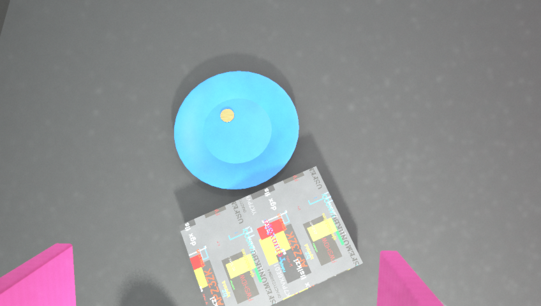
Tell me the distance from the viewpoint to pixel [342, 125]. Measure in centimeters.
46.3

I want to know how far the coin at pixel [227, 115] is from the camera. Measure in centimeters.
46.7

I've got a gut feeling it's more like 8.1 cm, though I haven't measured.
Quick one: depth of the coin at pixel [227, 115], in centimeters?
46.7

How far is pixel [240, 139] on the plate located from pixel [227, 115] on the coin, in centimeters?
3.9

